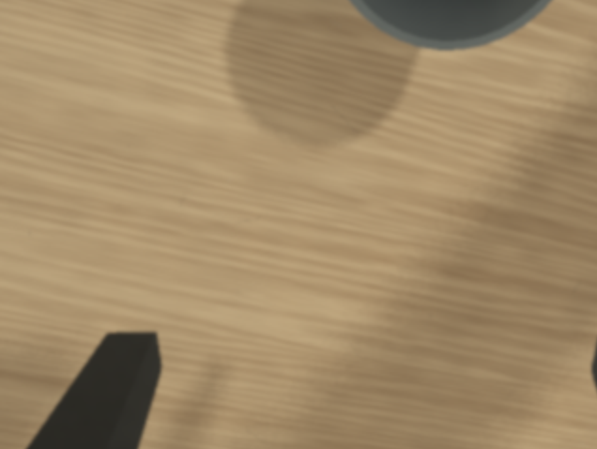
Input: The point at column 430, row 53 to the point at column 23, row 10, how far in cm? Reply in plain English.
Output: Straight-line distance, the point at column 430, row 53 to the point at column 23, row 10: 18.4 cm.
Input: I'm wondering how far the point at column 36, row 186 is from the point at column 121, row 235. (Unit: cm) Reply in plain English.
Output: The vector from the point at column 121, row 235 to the point at column 36, row 186 has a length of 4.7 cm.
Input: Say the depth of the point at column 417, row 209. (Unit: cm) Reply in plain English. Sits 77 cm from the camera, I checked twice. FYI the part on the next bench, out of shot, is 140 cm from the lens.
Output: The z-distance from the camera to the point at column 417, row 209 is 77 cm.
